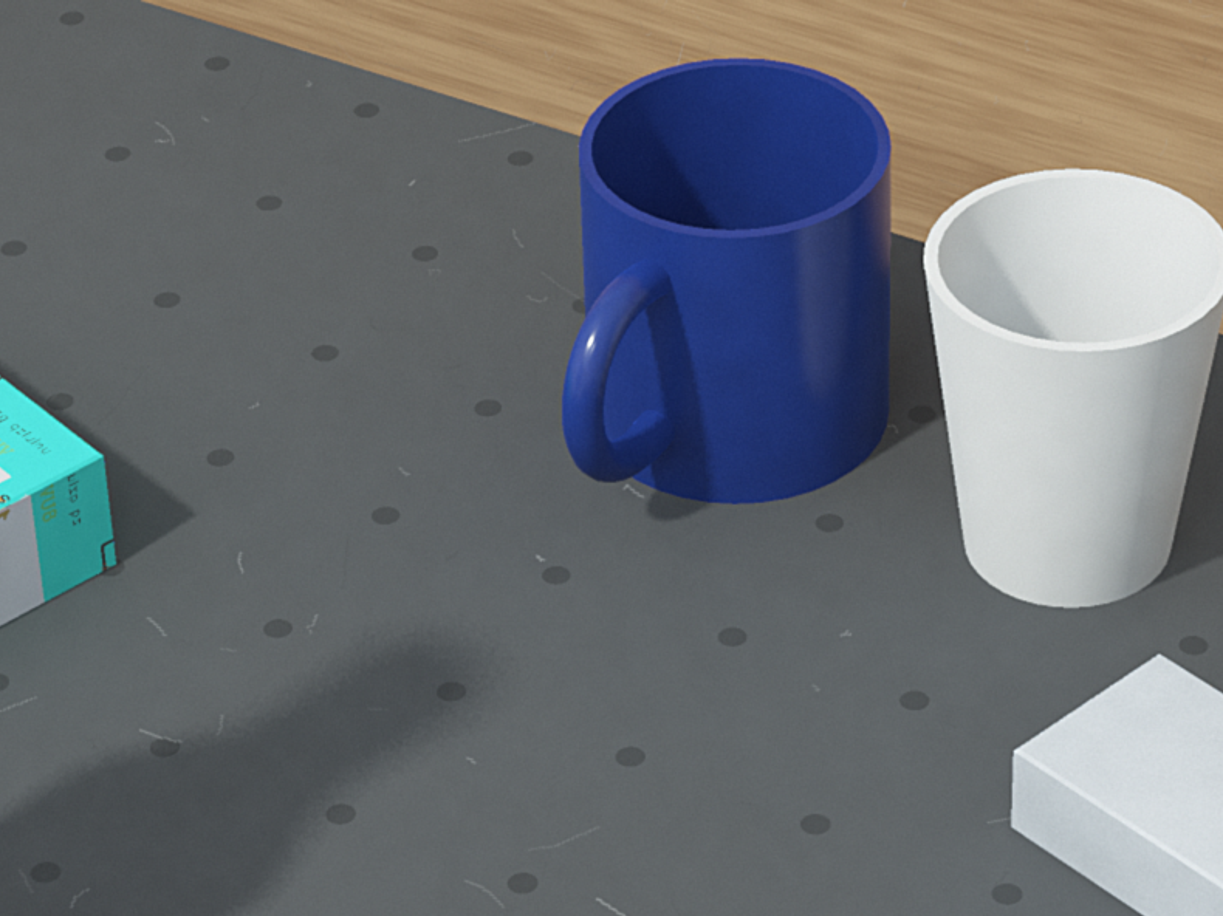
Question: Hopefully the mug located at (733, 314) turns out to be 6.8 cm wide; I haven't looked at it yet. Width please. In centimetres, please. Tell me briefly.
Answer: 7.4 cm, roughly.

